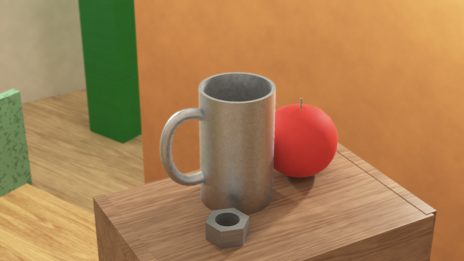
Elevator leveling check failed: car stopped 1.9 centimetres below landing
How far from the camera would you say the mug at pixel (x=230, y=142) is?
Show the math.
Physical span ≈ 9.6 cm
Opposite edges: (160, 141), (273, 144)
Span in pixels = √((273 - 160)² + (144 - 141)²) = 113 px
Focal length ≈ 790 px
Depth = focal length · physical span / span in pixels = 790 · 9.6 / 113 = 67.1 cm
